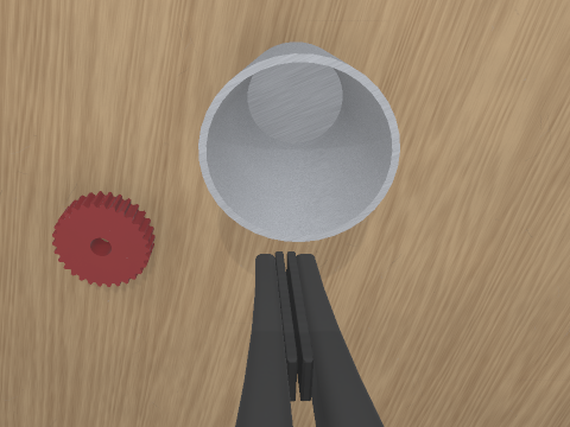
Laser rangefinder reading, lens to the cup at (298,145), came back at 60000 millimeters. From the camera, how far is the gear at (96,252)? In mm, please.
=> 317 millimeters
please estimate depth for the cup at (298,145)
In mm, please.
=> It looks closer to 294 millimeters, so I'd double-check that 60000 millimeters.
